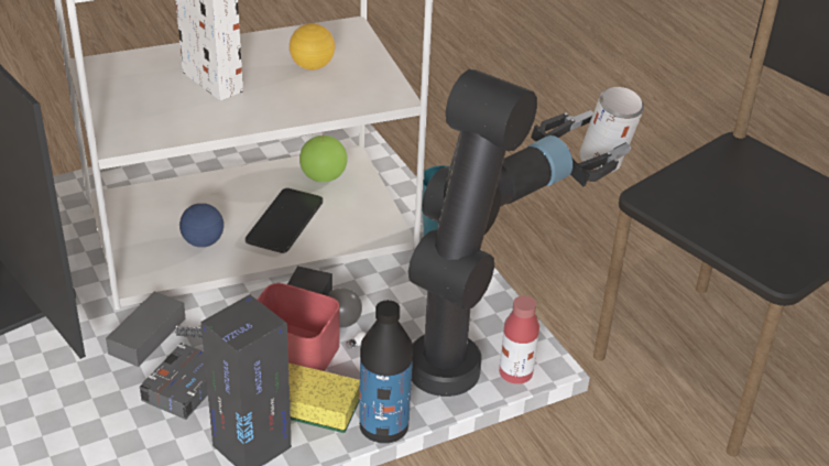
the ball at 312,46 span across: 0.06 m
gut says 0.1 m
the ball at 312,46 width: 0.06 m
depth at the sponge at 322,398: 1.59 m
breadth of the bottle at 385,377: 0.06 m
